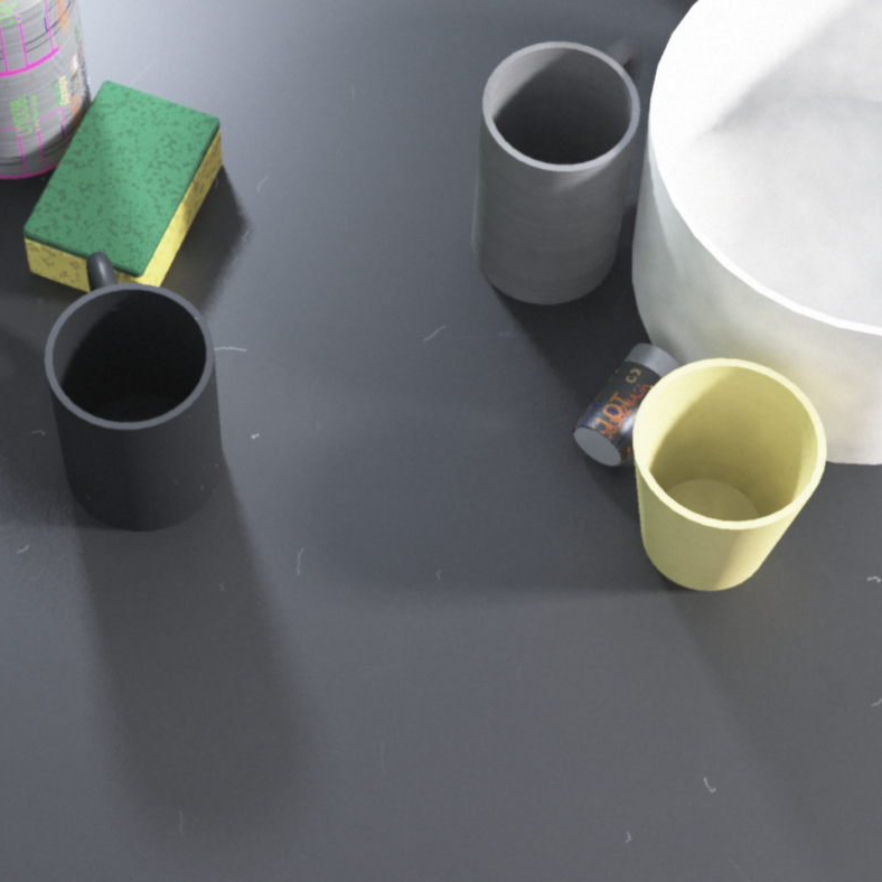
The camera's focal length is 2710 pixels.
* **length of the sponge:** 94 millimetres
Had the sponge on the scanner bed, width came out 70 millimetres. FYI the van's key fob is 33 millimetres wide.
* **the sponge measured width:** 70 millimetres
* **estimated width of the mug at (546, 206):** 69 millimetres
